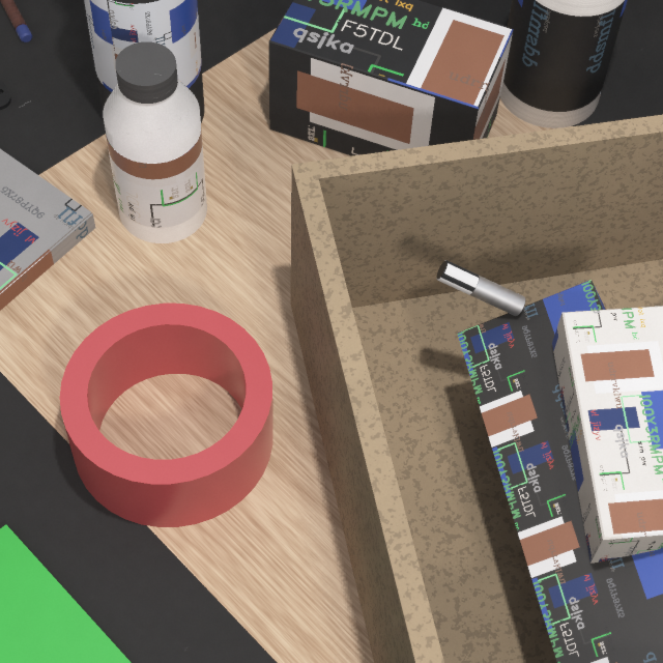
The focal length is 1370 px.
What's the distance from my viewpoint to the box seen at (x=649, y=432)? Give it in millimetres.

596 millimetres

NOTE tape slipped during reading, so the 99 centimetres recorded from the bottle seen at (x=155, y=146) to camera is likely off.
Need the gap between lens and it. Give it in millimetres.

700 millimetres

